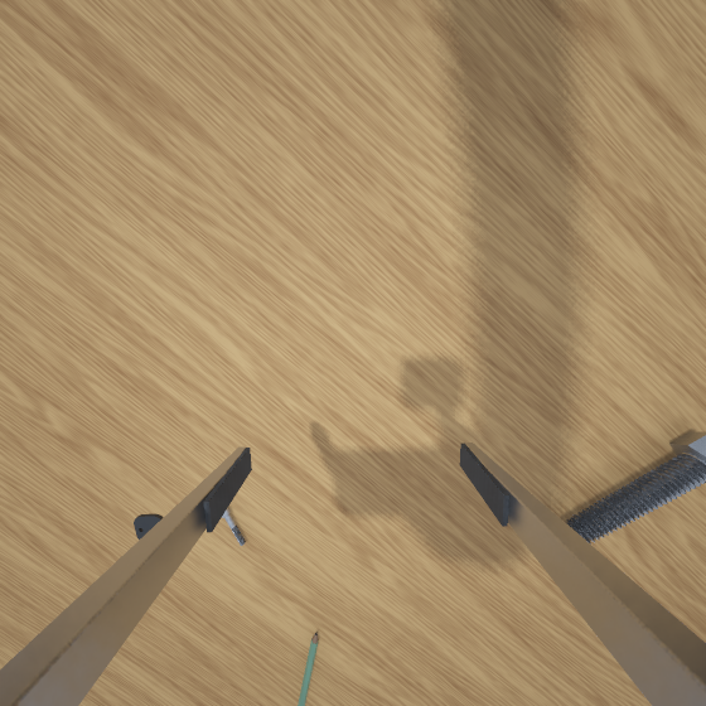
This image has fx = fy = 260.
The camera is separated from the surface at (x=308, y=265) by 19.3 centimetres.
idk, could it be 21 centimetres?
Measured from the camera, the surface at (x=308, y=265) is 19.3 centimetres away.
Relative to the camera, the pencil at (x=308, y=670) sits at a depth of 25.2 centimetres.
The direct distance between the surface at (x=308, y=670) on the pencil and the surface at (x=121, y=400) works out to 30.5 centimetres.
